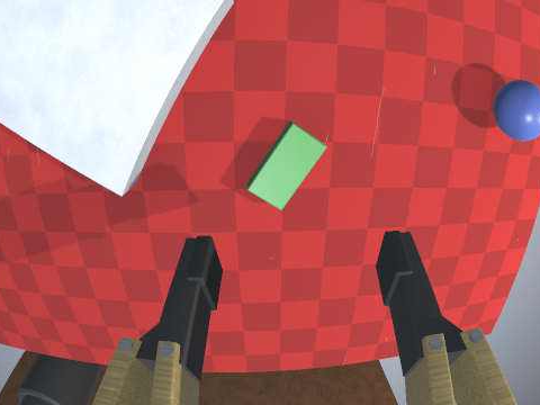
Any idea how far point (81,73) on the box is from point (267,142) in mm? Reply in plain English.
About 113 millimetres apart.
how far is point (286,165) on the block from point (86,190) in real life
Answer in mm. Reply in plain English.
Straight line: 133 millimetres.
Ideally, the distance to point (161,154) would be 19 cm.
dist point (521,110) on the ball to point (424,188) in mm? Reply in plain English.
Just about 87 millimetres.
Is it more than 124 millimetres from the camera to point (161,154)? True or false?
True.
